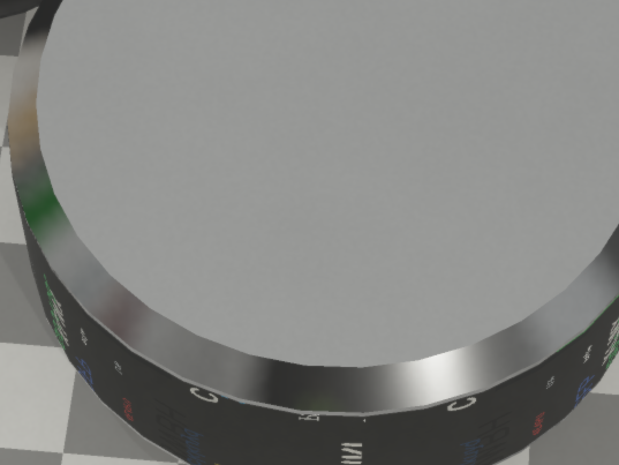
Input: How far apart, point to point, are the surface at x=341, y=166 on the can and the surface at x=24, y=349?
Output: Straight line: 2.2 inches.
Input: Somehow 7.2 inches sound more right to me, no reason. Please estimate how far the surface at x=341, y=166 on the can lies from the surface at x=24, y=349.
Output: Straight line: 2.2 inches.
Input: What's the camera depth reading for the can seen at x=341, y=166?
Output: Looks like 11.5 inches.
